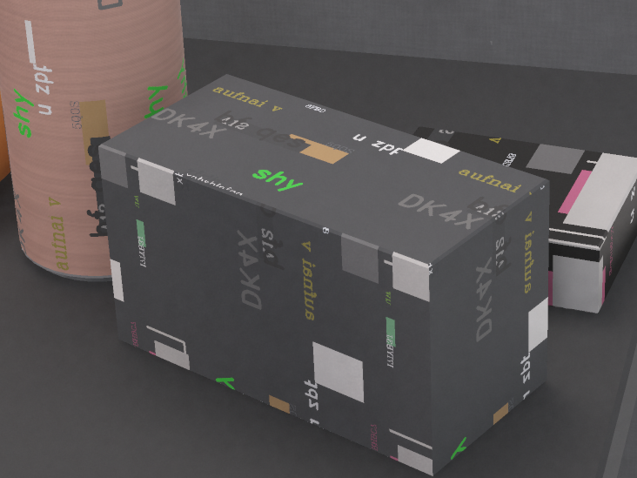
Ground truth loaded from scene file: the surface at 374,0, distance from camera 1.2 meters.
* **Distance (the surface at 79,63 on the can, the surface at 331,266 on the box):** 0.155 meters
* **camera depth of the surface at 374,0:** 1.2 meters
